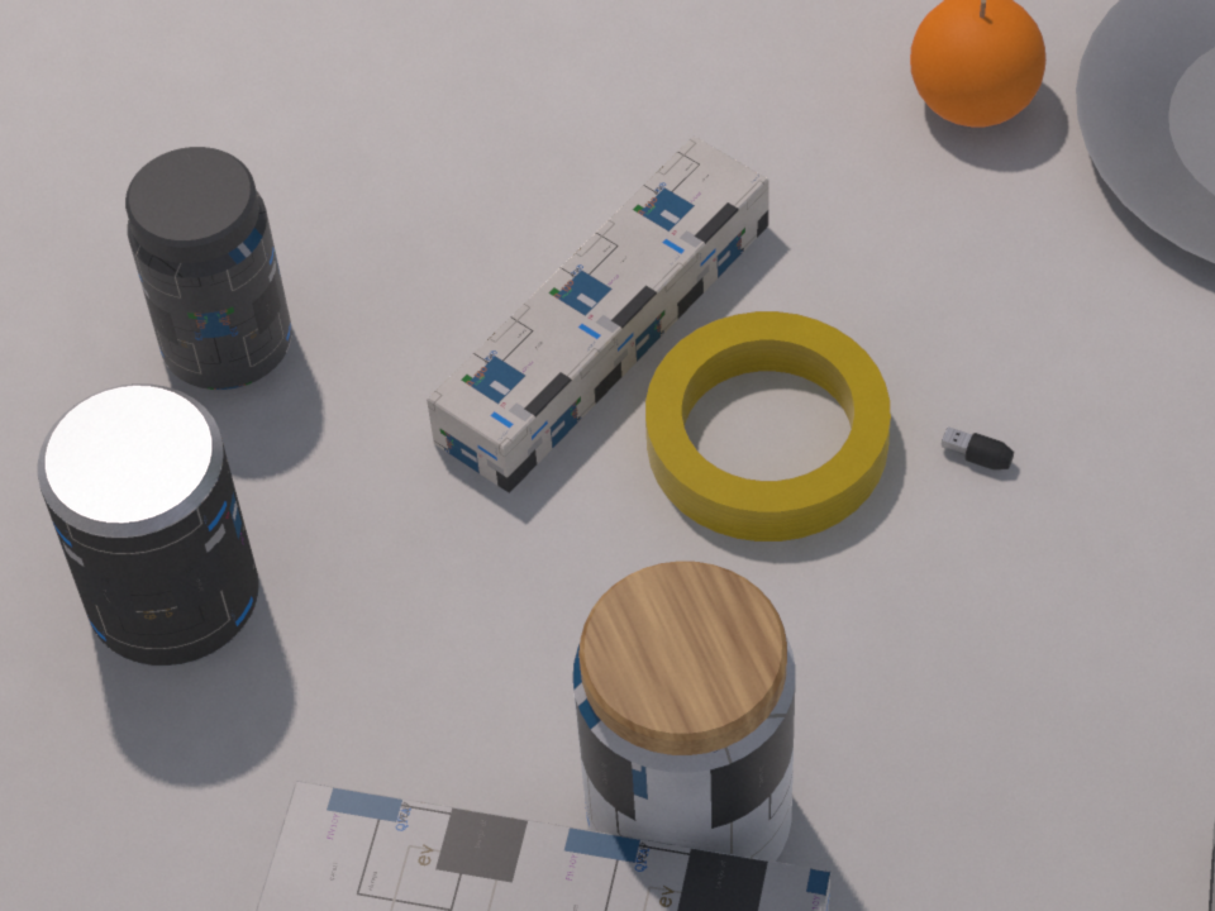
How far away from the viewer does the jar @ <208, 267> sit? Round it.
The camera depth at the jar @ <208, 267> is 1.2 metres.
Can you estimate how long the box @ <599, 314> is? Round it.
The true length of the box @ <599, 314>, not its pixel size, is 0.2 metres.
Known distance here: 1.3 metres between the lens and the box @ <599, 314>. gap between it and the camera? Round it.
The camera depth at the box @ <599, 314> is 1.3 metres.
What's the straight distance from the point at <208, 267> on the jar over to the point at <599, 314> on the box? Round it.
A straight line from the point at <208, 267> on the jar to the point at <599, 314> on the box would be 0.2 metres long.
